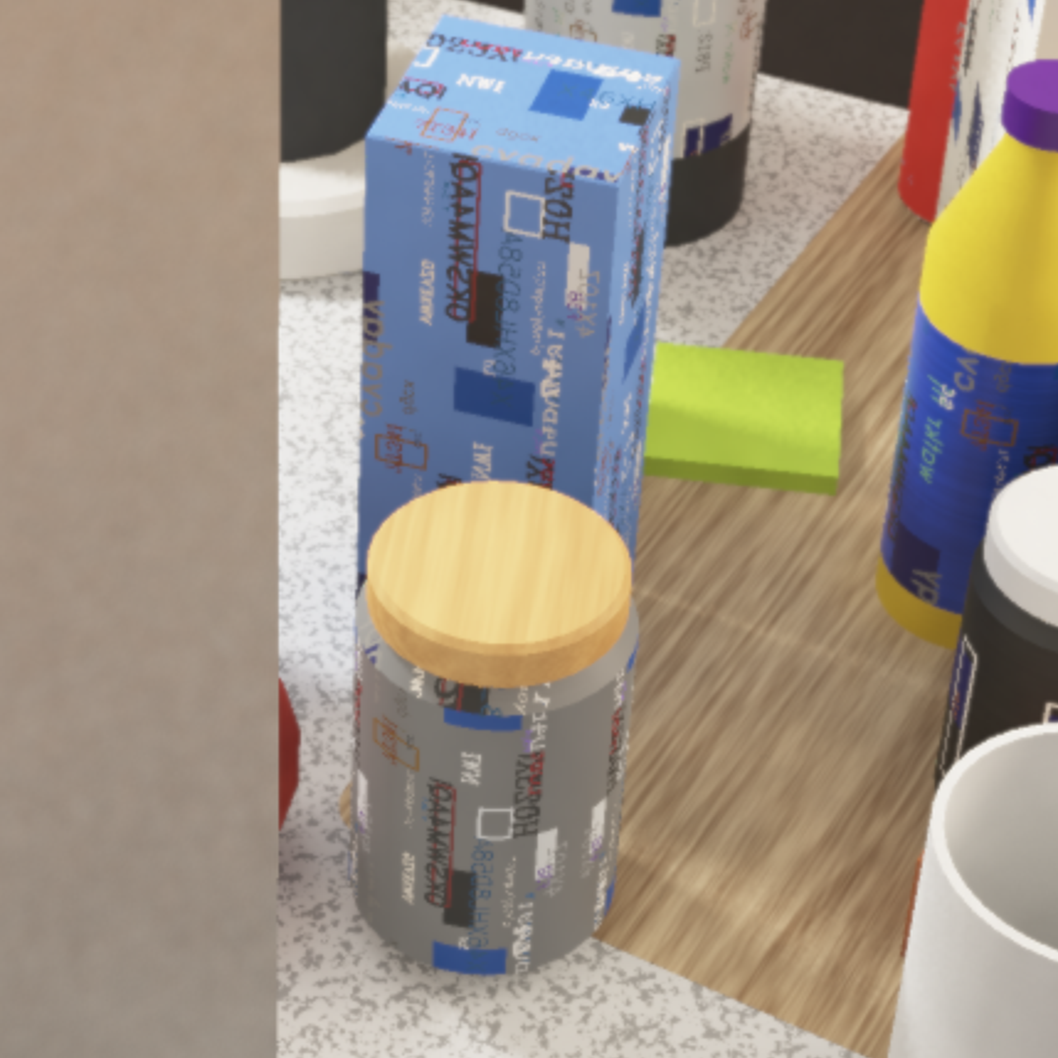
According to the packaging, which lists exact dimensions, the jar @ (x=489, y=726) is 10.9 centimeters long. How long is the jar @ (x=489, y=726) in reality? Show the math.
True size ≈ 10.9 cm, as given
There's nothing to calculate: the length is 10.9 cm.
